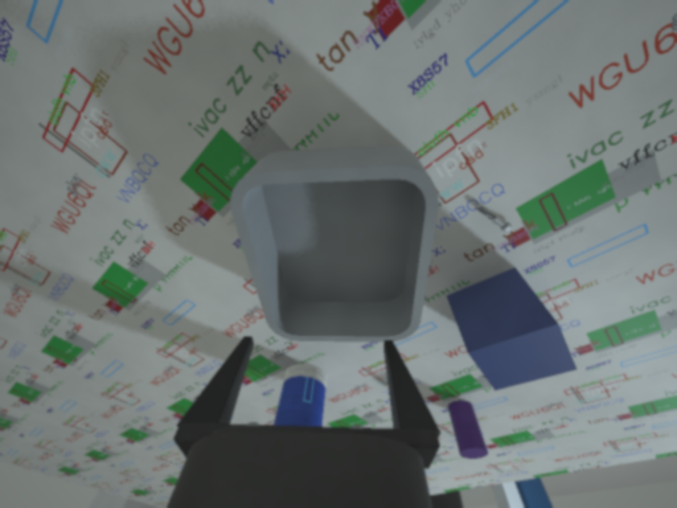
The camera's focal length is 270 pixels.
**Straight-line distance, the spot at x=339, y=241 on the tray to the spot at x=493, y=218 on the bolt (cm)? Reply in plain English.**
A string stretched from the spot at x=339, y=241 on the tray to the spot at x=493, y=218 on the bolt would measure 11.2 centimetres.

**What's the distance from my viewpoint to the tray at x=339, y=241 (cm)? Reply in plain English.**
The depth of the tray at x=339, y=241 is 21.2 centimetres.

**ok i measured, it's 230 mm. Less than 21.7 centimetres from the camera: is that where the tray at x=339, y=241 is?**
No.

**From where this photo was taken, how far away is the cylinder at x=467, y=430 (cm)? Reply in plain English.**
The z-distance from the camera to the cylinder at x=467, y=430 is 33.9 centimetres.

